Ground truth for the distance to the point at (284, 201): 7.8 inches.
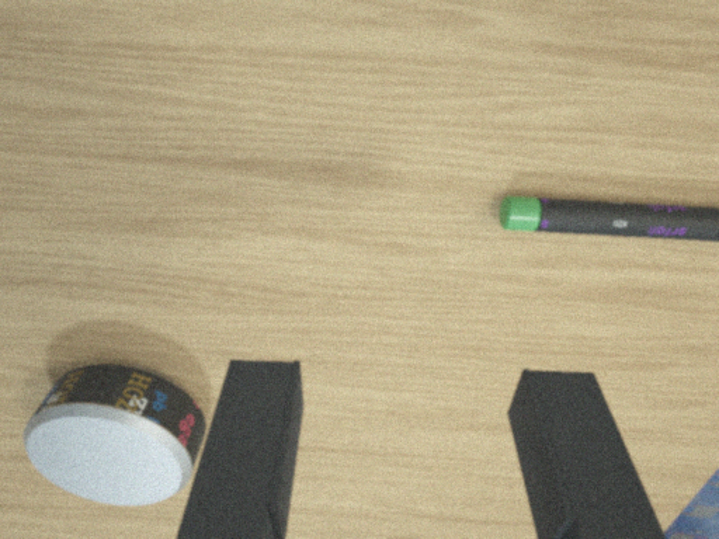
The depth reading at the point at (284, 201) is 7.8 inches.
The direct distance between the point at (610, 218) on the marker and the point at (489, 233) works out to 1.8 inches.
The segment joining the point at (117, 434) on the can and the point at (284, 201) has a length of 5.6 inches.
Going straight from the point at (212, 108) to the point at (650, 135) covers 6.3 inches.
